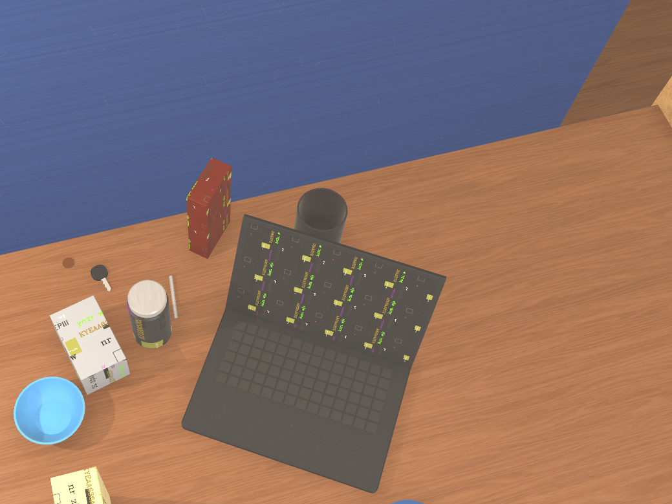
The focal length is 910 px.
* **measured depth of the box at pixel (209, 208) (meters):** 1.42
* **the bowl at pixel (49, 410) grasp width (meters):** 0.11
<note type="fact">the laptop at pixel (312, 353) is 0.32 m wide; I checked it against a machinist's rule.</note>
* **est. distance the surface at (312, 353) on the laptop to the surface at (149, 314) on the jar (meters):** 0.29
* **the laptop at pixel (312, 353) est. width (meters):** 0.32
